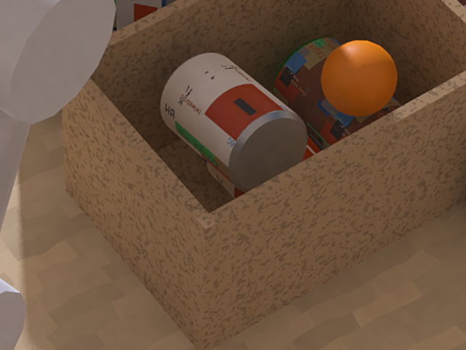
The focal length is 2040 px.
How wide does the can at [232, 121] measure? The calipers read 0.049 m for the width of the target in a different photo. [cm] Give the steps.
Depth ≈ 160.9 cm
Endpoints: (202, 156), (263, 87)
Size in pixels = √((263 − 202)² + (156 − 87)²) = 92 px
Physical size = depth × size in pixels / focal length = 160.9 × 92 / 2040 = 7.3 cm
